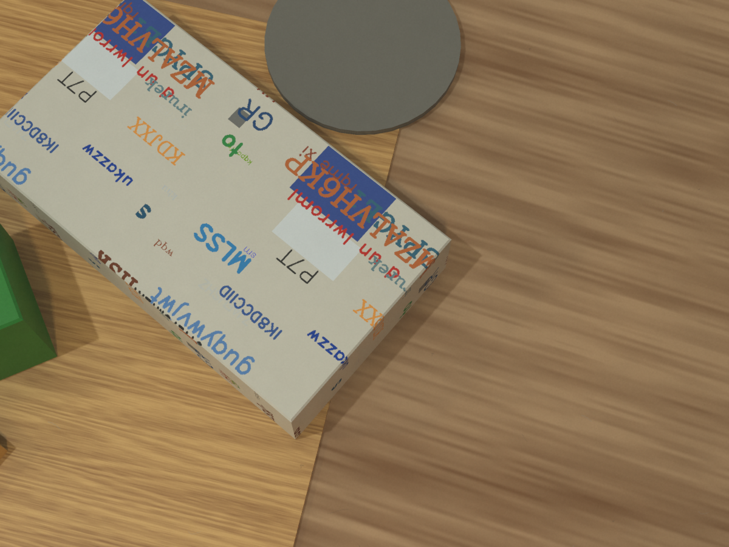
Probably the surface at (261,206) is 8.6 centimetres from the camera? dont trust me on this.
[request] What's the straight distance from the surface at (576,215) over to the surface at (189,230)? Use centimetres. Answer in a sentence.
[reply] Between the surface at (576,215) and the surface at (189,230), the distance is 17.1 centimetres.
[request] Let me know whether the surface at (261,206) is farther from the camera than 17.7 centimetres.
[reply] yes
